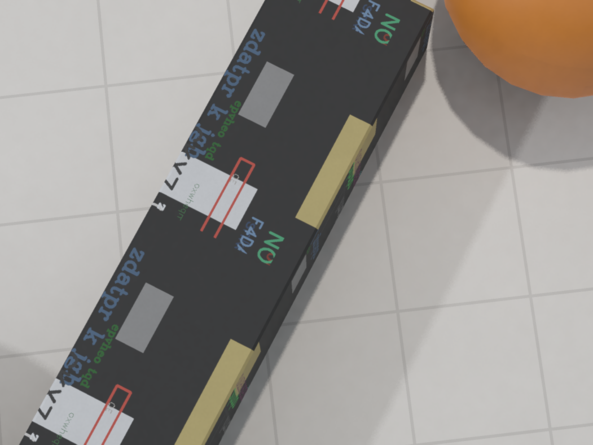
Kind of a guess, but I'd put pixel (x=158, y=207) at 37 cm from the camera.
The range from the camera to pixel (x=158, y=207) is 50.8 cm.
